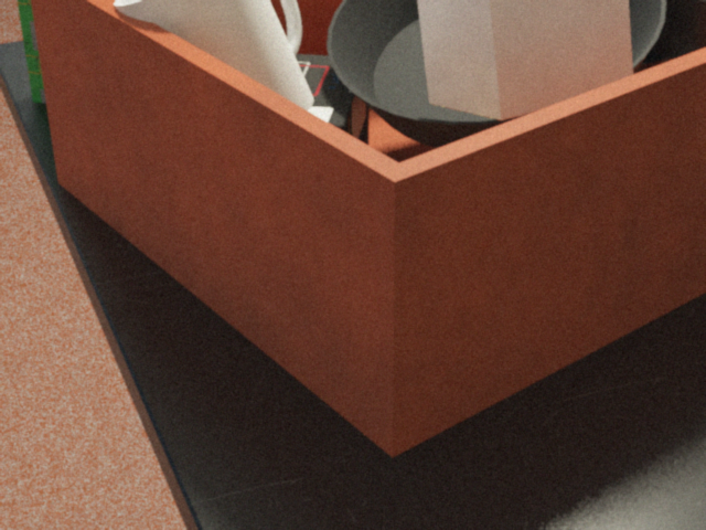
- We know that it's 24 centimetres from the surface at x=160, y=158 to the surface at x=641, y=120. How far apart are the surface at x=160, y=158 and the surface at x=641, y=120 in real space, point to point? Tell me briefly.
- 24 centimetres, as you mentioned.
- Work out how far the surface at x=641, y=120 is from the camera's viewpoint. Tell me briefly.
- The camera is 56.9 centimetres from the surface at x=641, y=120.
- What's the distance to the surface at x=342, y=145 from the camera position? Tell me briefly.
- That's 51.4 centimetres.
